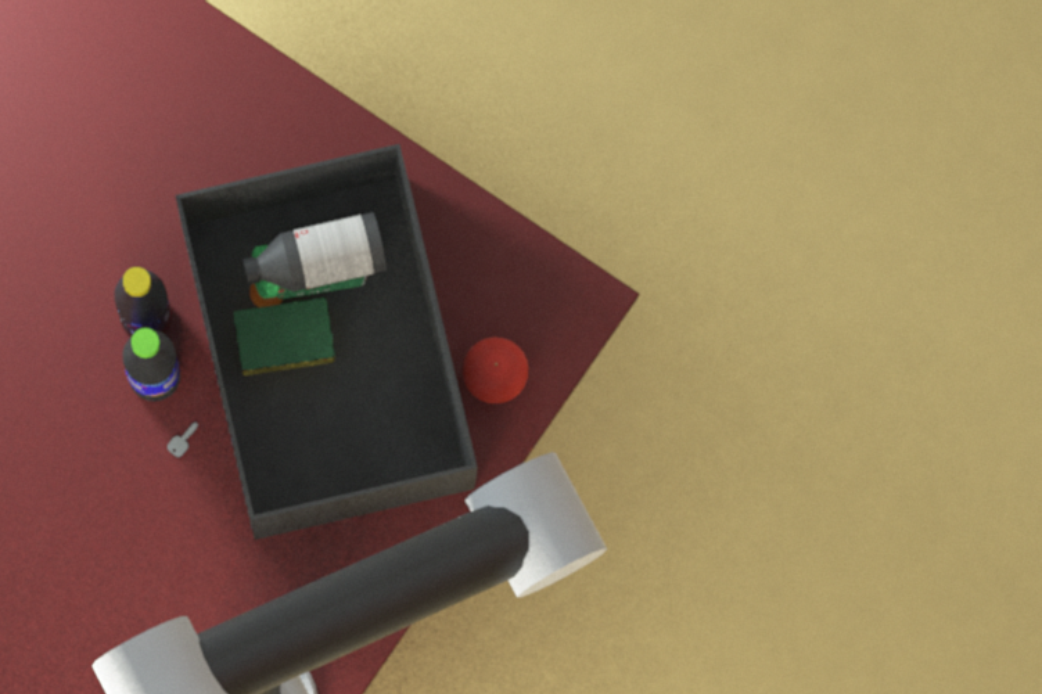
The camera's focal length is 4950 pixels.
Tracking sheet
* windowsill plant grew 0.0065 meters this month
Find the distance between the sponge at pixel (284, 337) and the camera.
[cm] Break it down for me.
True span ≈ 7.2 cm
Endpoints: (279, 305), (289, 367)
Apparent span = √((289 − 279)² + (367 − 305)²) = 63 px
Distance = focal length × true span ÷ apparent span = 4950 × 7.2 ÷ 63 = 565.7 cm
